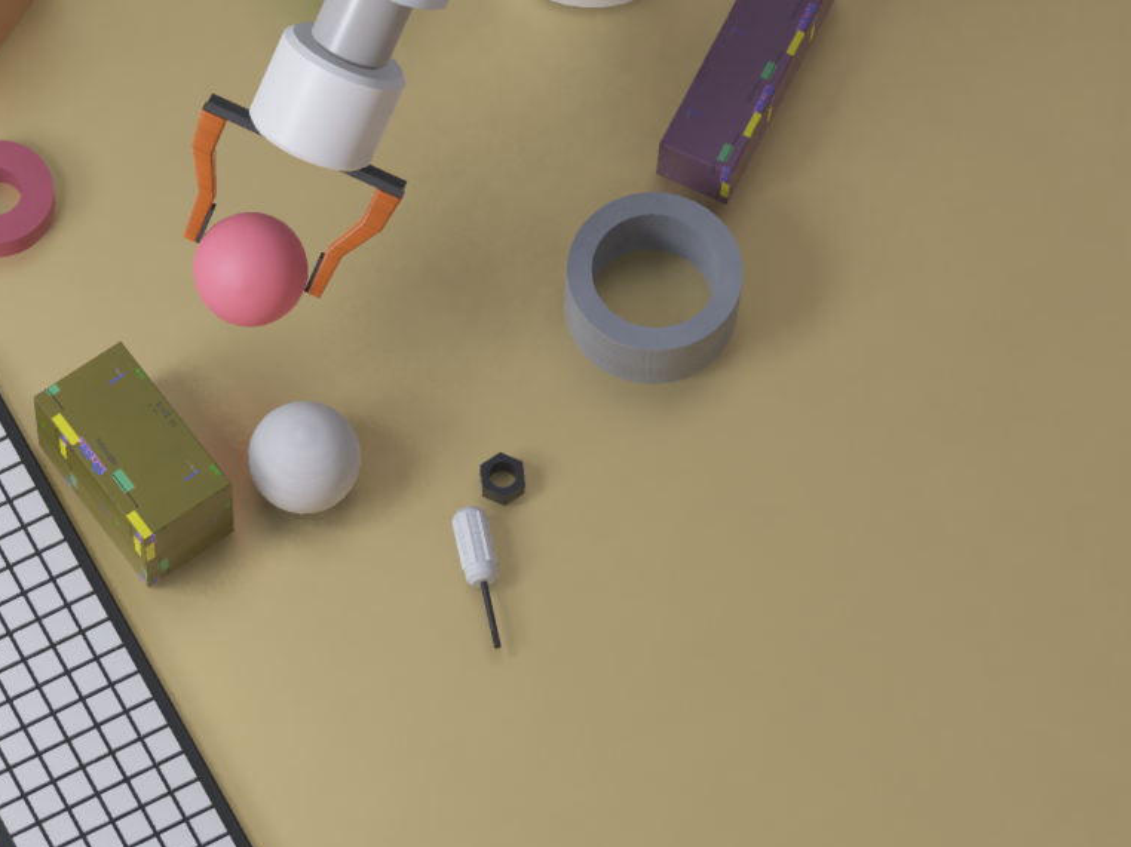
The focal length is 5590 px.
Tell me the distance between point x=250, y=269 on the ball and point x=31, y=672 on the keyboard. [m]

0.3 m.

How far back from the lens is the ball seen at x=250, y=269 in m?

3.2 m.

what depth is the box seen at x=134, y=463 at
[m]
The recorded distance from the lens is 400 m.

That 400 m doesn't fit this picture. I'd estimate 3.3 m.

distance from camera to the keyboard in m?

3.3 m.

